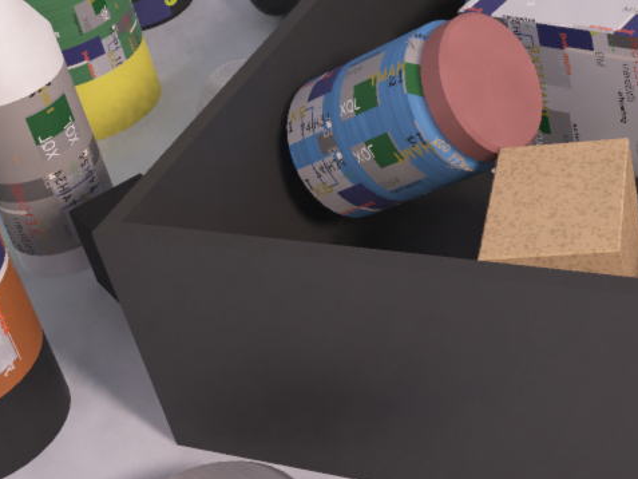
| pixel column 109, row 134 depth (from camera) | 916 mm. |
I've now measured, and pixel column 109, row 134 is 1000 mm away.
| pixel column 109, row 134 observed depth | 1000 mm. |
